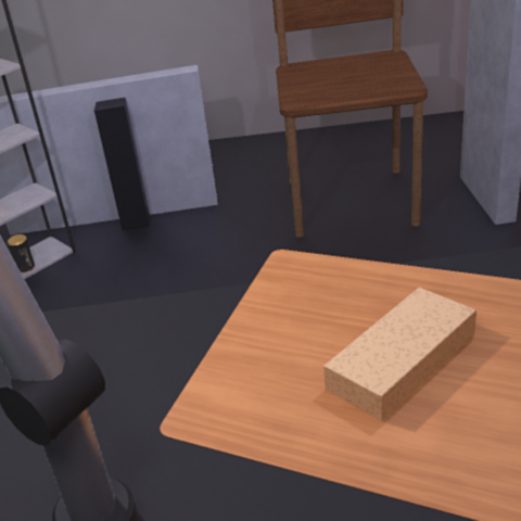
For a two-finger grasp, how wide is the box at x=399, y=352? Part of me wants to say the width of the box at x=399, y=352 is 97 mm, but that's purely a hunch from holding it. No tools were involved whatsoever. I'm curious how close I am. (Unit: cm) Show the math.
Distance ~ 73.5 cm
Opposite edges: (376, 323), (426, 376)
Span in pixels = sqrt((426 - 376)**2 + (376 - 323)**2) = 73 px
Focal length ~ 730 px
True span = distance * span in pixels / focal length = 73.5 * 73 / 730 = 7.3 cm
